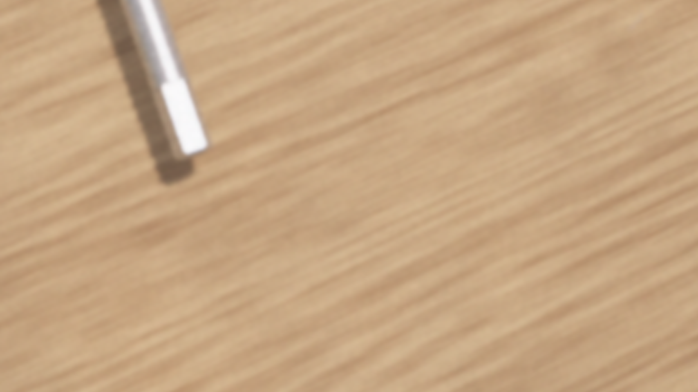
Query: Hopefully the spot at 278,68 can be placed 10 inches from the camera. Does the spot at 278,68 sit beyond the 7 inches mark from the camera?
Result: Nope.
